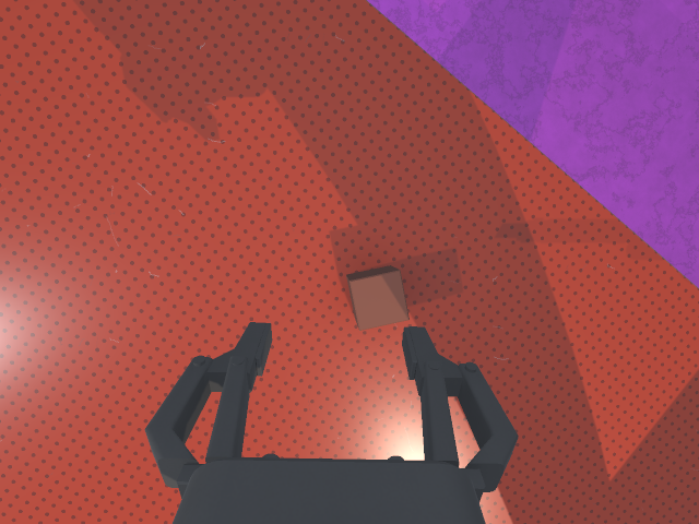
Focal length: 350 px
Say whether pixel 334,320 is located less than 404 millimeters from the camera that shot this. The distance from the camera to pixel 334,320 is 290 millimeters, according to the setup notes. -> Yes
